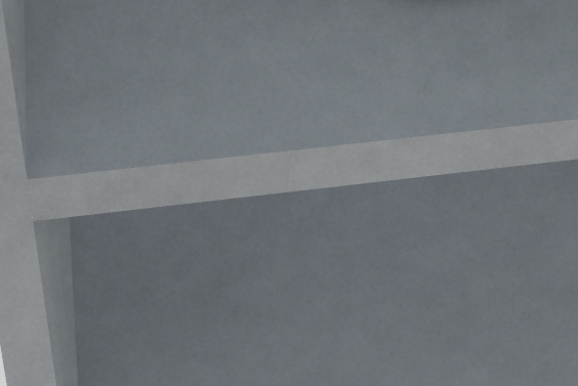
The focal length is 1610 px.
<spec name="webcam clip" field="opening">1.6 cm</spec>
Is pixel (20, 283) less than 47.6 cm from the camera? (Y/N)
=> Y.
